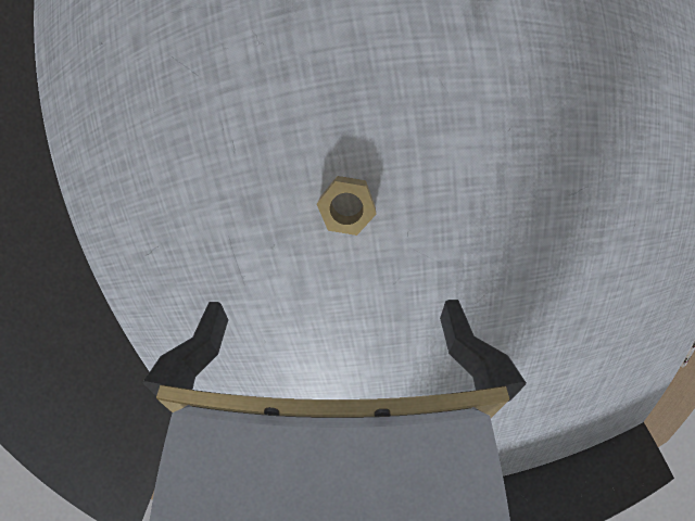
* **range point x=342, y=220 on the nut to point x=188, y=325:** 0.18 m
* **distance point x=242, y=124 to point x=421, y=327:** 0.204 m
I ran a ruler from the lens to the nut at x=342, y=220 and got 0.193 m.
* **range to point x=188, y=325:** 0.255 m
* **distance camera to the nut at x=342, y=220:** 0.193 m
